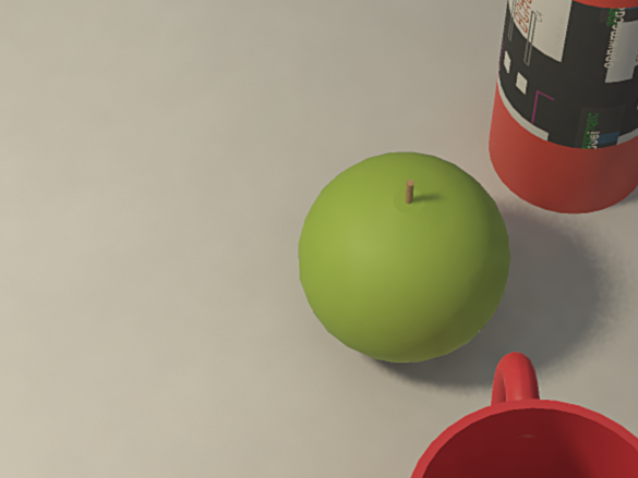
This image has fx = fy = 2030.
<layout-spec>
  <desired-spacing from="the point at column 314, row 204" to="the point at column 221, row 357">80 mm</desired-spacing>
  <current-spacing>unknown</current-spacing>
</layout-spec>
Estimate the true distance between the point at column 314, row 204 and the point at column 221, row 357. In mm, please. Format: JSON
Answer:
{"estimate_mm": 66}
